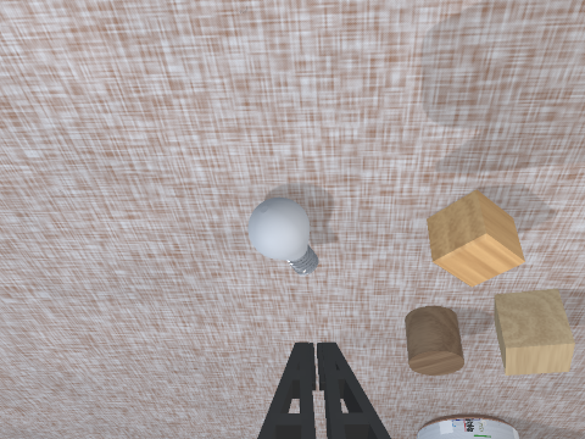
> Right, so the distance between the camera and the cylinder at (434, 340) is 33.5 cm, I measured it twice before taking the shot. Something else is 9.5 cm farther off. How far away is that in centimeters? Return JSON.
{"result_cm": 43}
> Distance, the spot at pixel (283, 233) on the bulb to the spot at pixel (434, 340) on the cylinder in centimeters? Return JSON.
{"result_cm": 14}
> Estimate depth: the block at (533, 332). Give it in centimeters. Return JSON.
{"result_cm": 31.4}
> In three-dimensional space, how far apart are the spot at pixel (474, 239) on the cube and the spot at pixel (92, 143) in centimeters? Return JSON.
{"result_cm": 19.2}
